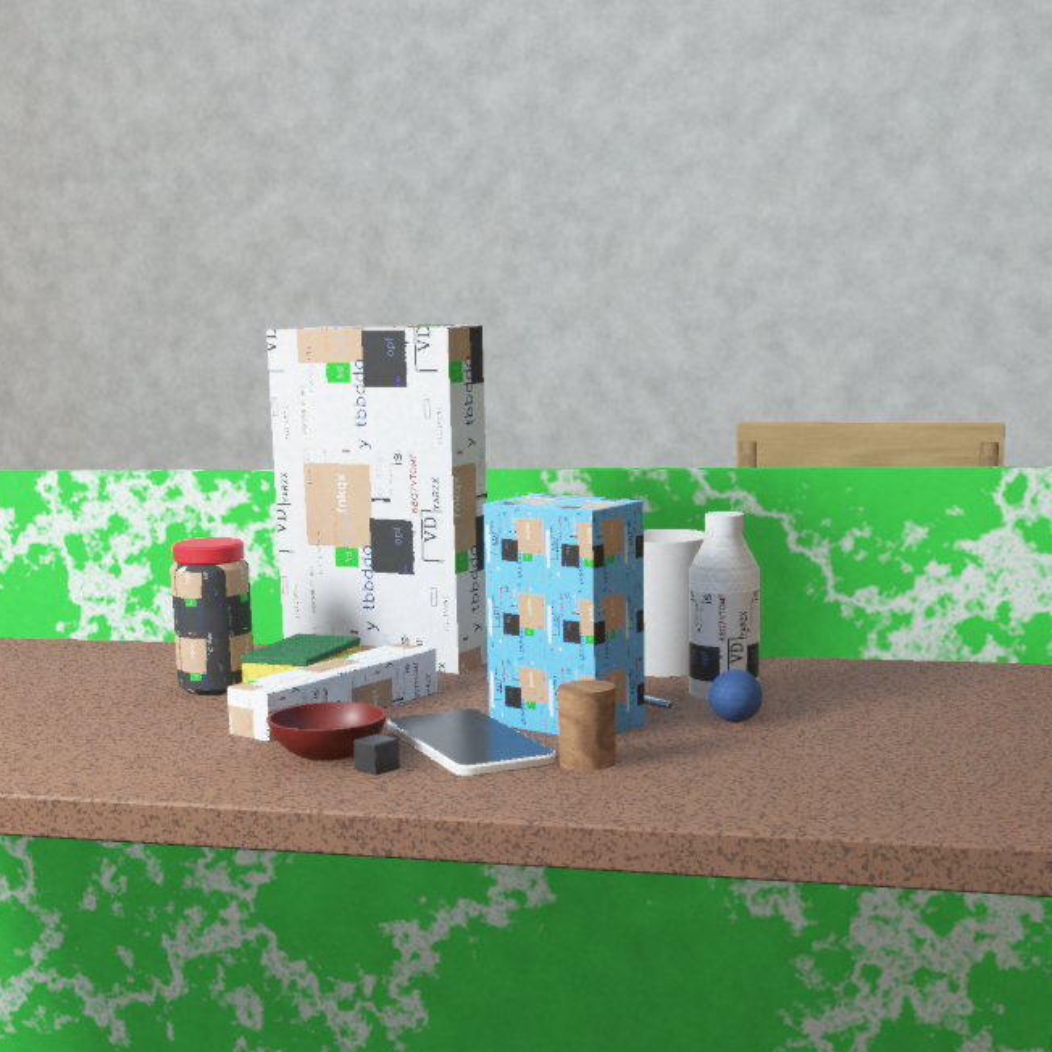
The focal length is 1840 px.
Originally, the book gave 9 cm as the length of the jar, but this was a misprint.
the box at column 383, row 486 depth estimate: 157 cm
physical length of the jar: 13 cm
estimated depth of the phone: 131 cm
